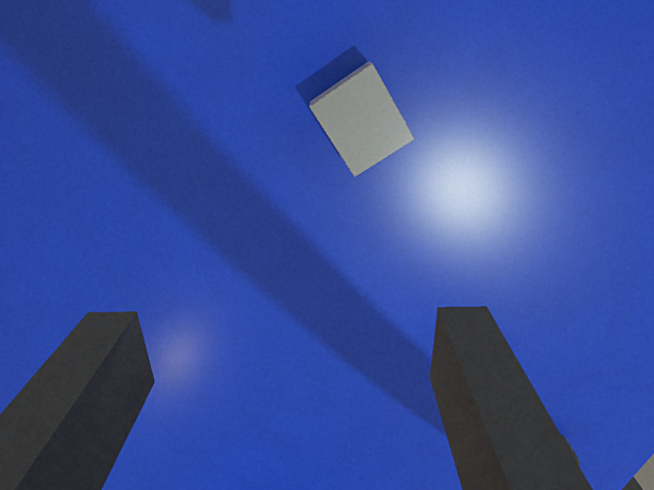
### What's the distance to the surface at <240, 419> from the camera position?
approx. 423 millimetres

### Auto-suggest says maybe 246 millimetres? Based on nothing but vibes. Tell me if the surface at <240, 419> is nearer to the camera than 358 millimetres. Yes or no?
no

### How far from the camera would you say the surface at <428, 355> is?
approx. 392 millimetres

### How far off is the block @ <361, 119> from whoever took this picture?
approx. 278 millimetres

